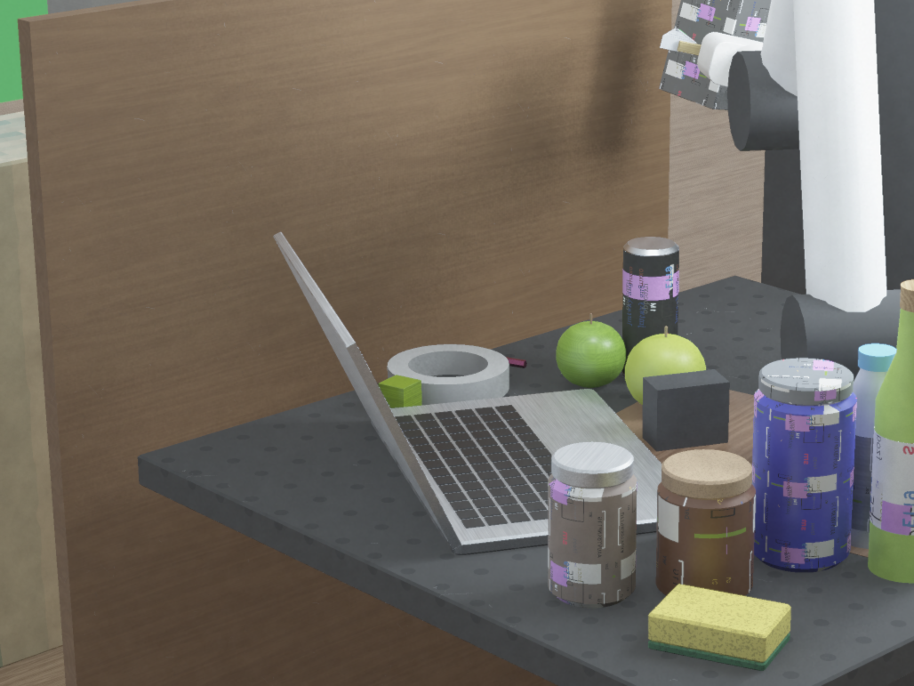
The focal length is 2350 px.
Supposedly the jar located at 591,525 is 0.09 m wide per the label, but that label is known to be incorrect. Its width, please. Approx. 0.07 m.
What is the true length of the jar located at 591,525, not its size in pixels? Approx. 0.12 m.
